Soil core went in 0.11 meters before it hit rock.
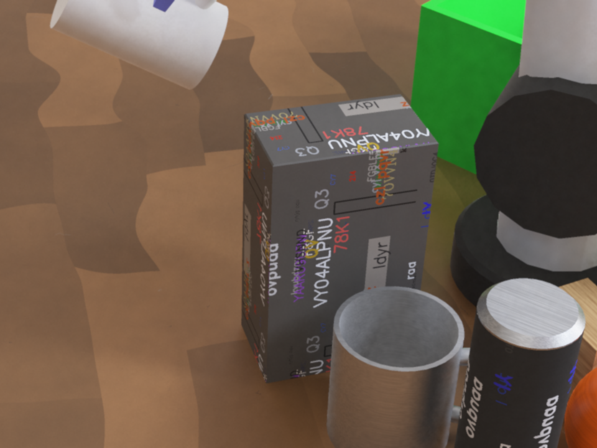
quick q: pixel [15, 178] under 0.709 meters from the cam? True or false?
false

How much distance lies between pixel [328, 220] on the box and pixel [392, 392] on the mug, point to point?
about 0.103 meters

